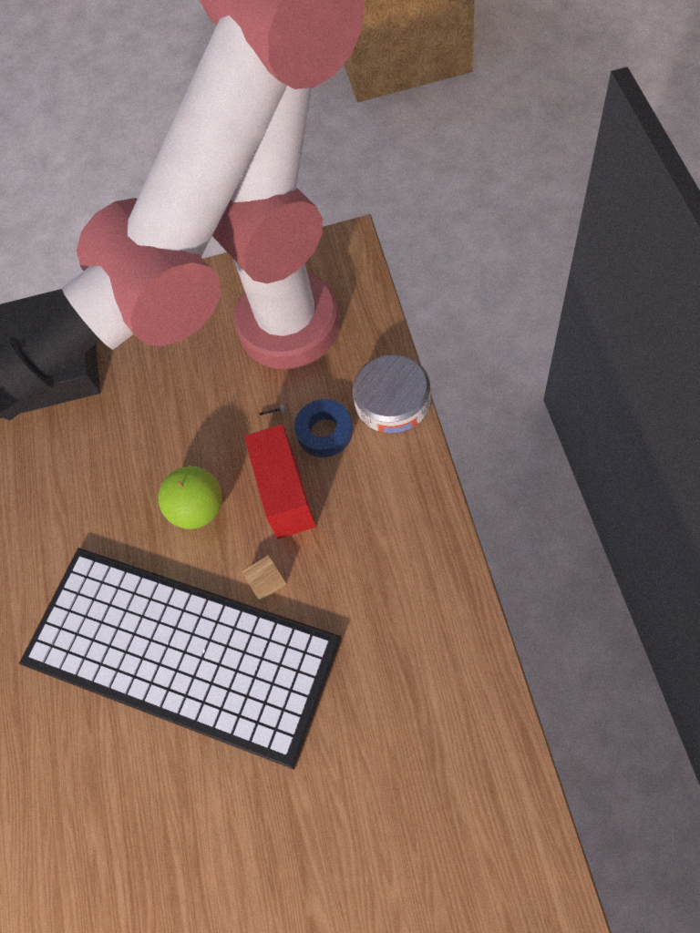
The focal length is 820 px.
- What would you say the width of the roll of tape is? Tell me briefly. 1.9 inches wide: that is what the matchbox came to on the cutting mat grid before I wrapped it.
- Somewhere near 2.4 inches.
